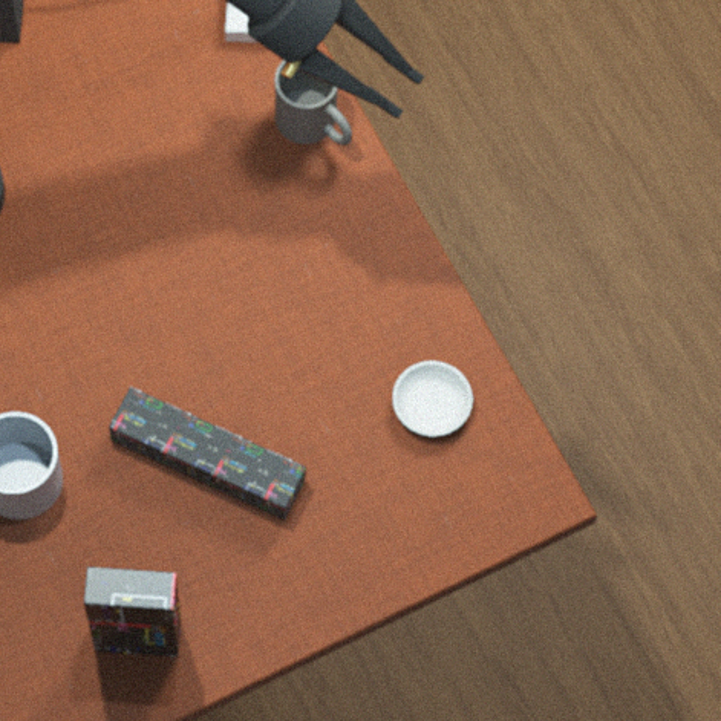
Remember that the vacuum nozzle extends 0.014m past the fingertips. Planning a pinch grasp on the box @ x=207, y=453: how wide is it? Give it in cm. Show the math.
Depth ≈ 266.1 cm
Opposite edges: (196, 477), (219, 427)
Span in the image = √((219 − 196)² + (477 − 427)²) = 55 px
Focal length ≈ 2630 px
True span = depth × span in the image / focal length = 266.1 × 55 / 2630 = 5.6 cm
